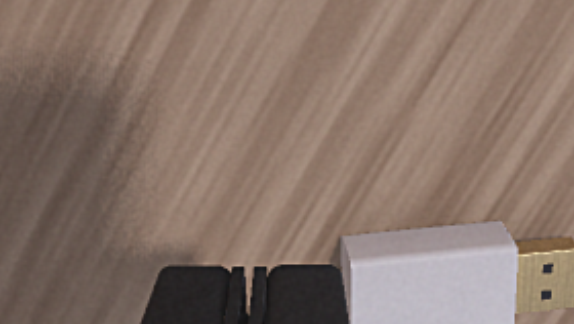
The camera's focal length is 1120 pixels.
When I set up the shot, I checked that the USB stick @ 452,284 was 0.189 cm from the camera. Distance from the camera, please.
About 0.189 m, going by the photo. Is 0.189 cm a typo?
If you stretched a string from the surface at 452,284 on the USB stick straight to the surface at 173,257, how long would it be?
about 0.047 m
